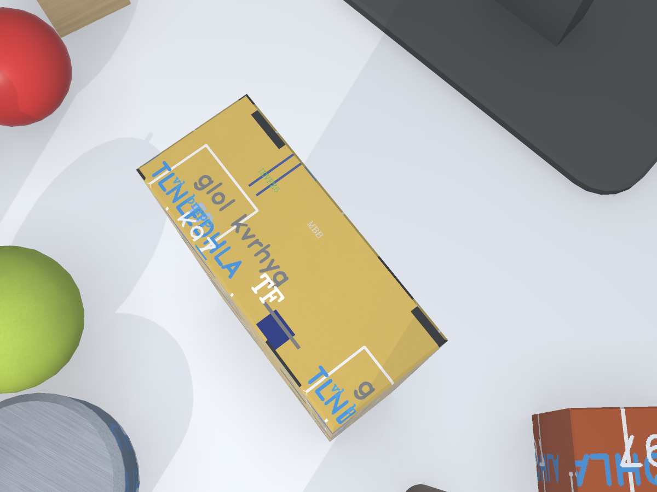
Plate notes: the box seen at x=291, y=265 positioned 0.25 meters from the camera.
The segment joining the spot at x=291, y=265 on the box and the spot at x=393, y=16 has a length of 0.32 meters.
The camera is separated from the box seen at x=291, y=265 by 0.25 meters.
